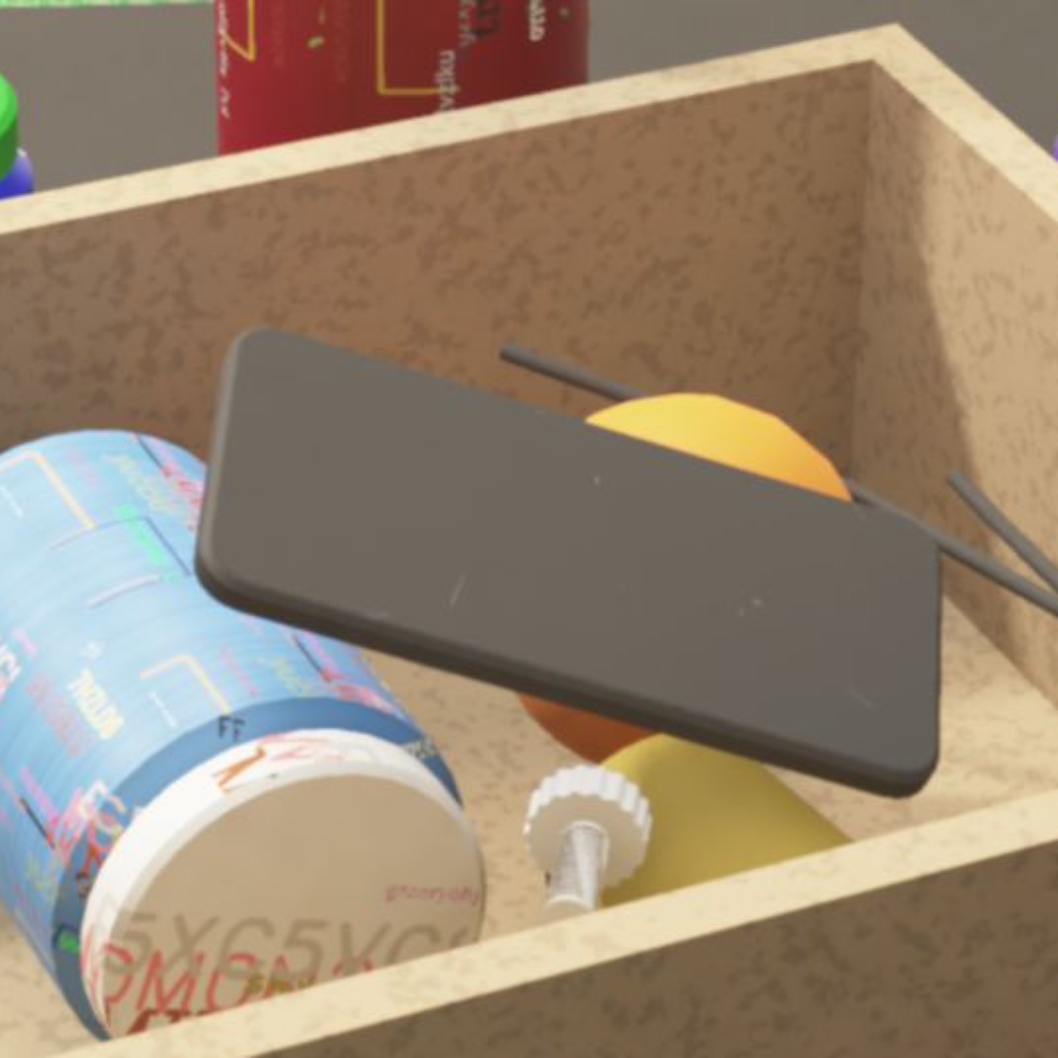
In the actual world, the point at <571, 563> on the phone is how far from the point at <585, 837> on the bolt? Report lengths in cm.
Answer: roughly 5.4 centimeters
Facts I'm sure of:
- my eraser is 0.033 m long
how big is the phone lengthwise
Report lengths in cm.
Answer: roughly 15.1 centimeters
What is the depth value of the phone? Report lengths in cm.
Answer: roughly 101.7 centimeters
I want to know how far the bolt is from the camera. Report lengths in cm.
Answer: roughly 101 centimeters
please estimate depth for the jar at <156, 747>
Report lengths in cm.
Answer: roughly 100.6 centimeters
